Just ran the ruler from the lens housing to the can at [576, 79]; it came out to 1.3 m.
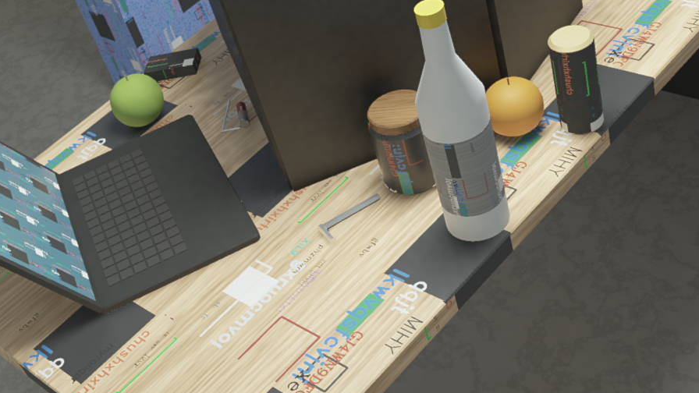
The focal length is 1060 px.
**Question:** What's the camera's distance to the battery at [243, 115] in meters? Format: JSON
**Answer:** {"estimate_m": 1.6}

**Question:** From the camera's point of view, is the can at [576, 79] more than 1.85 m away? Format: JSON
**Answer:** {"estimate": false}

